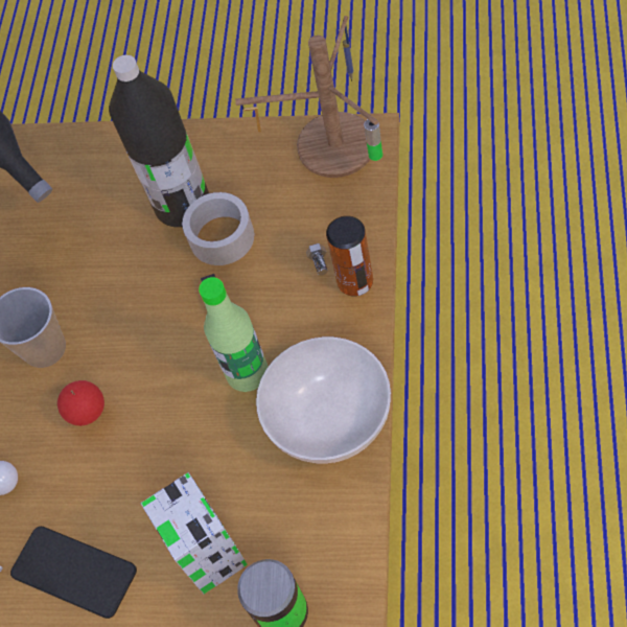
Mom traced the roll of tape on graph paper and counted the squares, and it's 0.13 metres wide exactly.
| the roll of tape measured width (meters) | 0.13 |
